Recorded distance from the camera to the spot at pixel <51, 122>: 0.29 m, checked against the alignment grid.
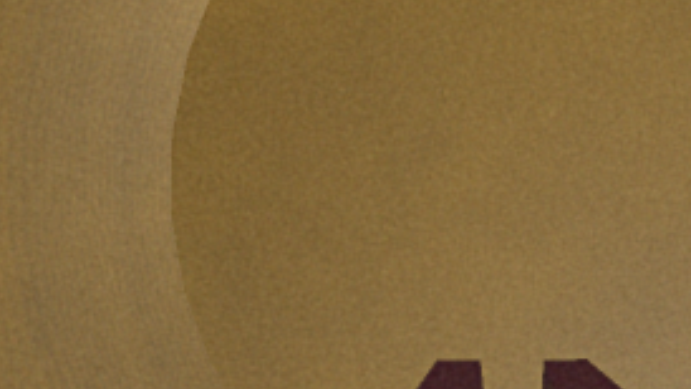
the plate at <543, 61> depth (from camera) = 0.3 m
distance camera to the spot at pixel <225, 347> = 0.314 m
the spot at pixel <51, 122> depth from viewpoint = 0.29 m
